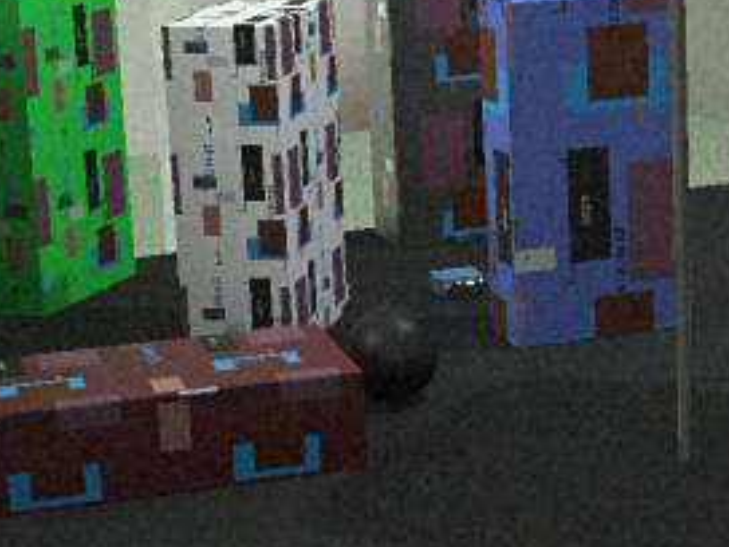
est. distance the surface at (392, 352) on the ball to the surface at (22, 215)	11.2 inches
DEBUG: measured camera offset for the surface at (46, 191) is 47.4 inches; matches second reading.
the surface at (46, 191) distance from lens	47.4 inches
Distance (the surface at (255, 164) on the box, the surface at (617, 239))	7.1 inches
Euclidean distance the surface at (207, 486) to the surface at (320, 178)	10.3 inches
